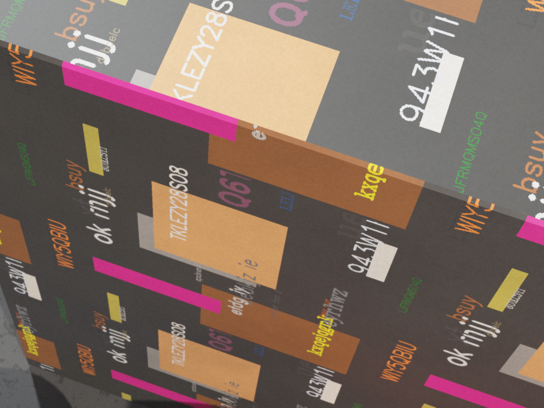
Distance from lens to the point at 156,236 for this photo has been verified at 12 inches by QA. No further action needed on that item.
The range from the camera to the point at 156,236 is 12 inches.
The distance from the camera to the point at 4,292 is 15.3 inches.
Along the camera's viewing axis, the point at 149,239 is 12.1 inches out.
